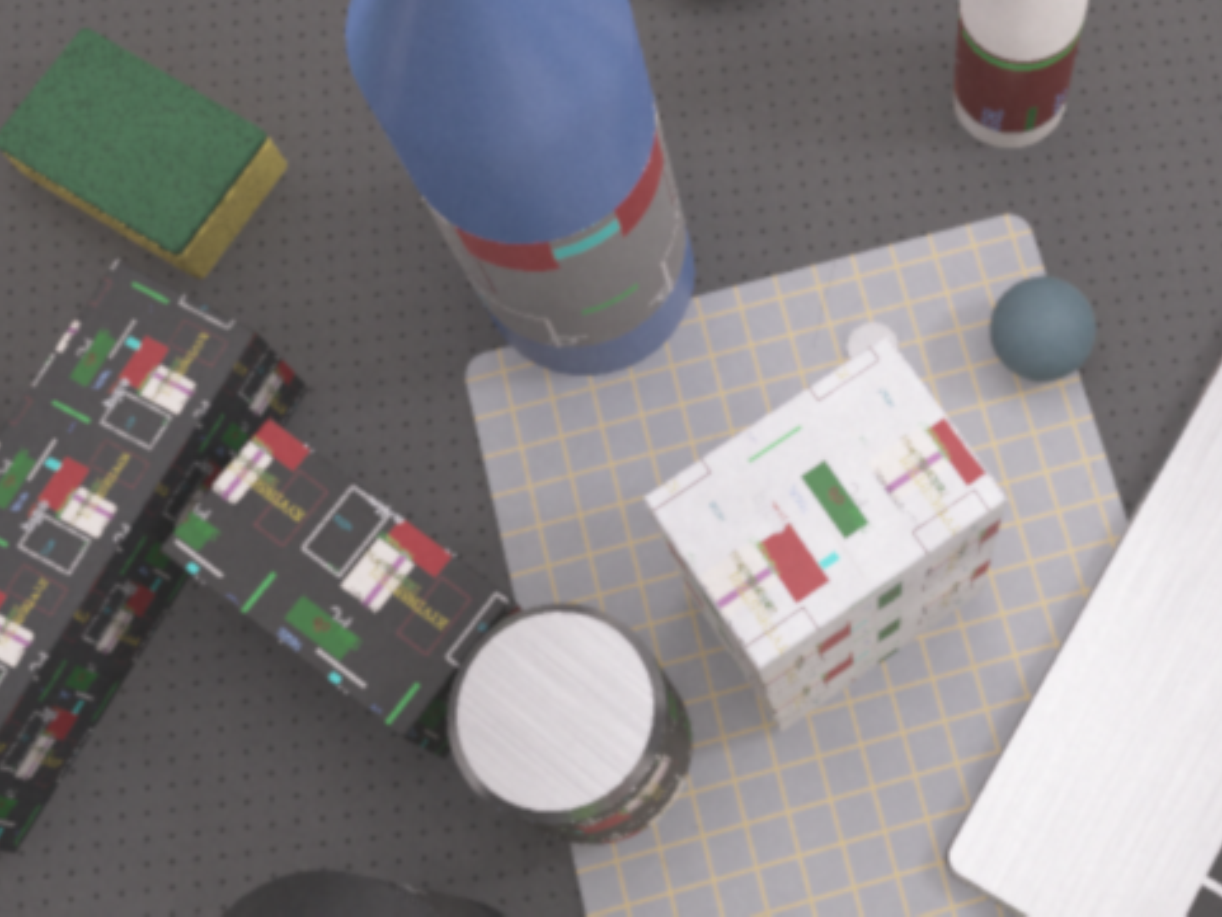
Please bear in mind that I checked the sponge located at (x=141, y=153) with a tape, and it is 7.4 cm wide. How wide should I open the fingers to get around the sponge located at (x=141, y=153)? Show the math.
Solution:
Real size = 7.4 cm, as given
No estimate is needed, so the answer is 7.4 cm.
